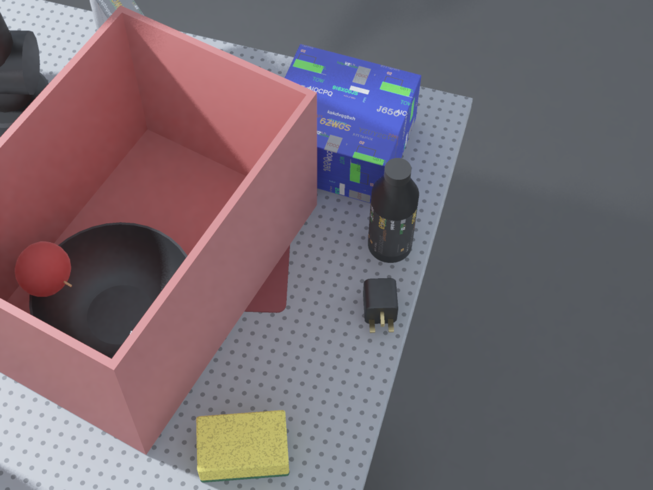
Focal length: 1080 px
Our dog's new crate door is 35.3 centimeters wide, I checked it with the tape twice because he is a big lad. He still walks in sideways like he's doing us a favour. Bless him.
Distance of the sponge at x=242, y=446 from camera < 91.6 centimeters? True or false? False
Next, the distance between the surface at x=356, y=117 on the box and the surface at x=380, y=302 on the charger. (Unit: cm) ~23.8 centimeters
